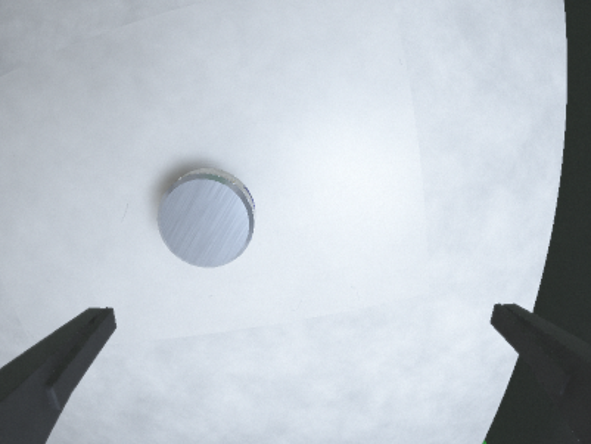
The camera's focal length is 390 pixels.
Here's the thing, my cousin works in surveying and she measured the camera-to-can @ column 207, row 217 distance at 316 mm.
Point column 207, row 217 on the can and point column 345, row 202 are 127 mm apart.
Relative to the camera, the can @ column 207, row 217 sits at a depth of 316 mm.
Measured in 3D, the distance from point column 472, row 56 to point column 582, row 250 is 352 mm.
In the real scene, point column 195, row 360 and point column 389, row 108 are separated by 332 mm, point to point.
